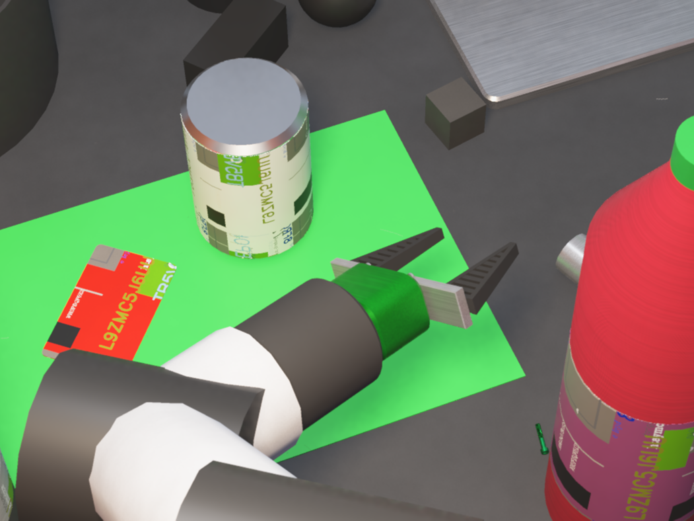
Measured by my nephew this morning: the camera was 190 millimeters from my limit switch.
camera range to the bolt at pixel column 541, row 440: 969 millimeters
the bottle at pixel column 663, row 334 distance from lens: 742 millimeters
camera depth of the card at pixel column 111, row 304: 1030 millimeters
